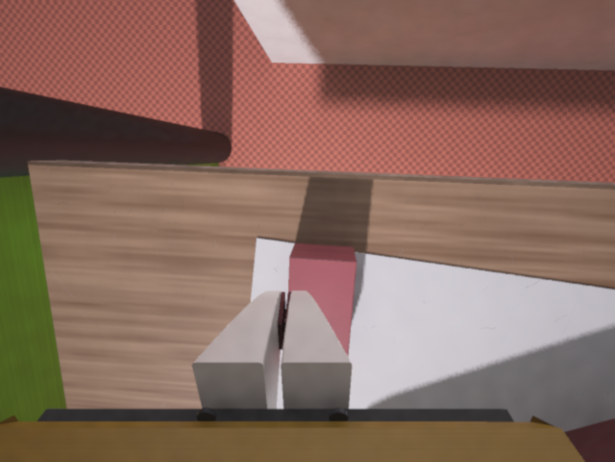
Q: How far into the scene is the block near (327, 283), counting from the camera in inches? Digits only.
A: 5.9
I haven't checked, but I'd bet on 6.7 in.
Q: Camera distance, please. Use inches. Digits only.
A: 5.9
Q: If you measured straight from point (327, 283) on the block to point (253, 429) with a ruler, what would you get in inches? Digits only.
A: 3.2
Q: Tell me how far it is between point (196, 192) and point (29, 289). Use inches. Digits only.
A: 13.3
